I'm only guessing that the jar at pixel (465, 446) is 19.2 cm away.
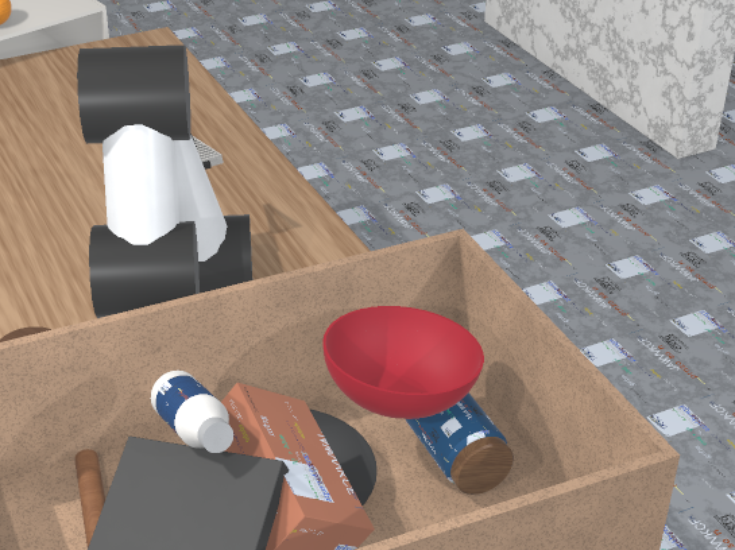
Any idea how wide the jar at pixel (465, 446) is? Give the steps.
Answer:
Distance: about 130.1 cm
Endpoints: (437, 462), (492, 423)
Size in pixels = sqrt((492 - 437)^2 + (462 - 423)^2) = 67 px
Focal length: about 1280 px
Actual size = distance * size in pixels / focal length = 130.1 * 67 / 1280 = 6.8 cm
